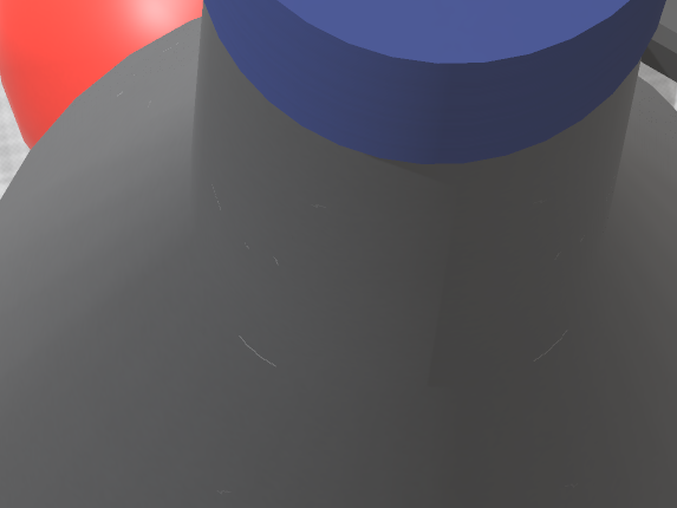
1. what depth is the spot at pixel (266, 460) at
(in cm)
26
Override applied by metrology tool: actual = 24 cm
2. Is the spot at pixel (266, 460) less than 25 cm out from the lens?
yes
